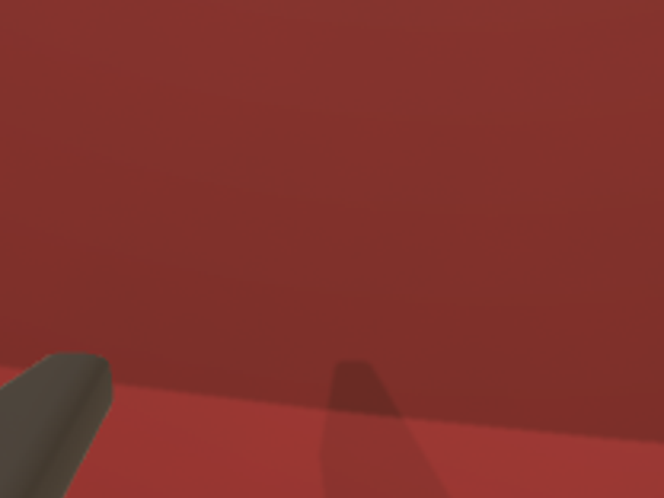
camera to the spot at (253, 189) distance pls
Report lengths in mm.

210 mm

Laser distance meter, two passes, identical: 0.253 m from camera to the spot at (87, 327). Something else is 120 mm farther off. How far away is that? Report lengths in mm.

373 mm

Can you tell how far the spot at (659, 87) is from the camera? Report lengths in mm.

192 mm

